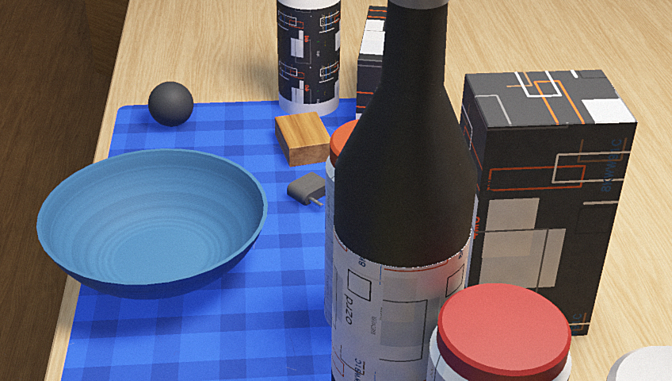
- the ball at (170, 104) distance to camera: 84.6 cm
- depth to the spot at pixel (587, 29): 106.5 cm
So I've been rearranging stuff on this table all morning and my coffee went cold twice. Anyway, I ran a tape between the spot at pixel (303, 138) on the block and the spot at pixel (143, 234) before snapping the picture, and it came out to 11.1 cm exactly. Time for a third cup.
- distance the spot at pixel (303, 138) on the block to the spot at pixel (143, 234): 11.1 cm
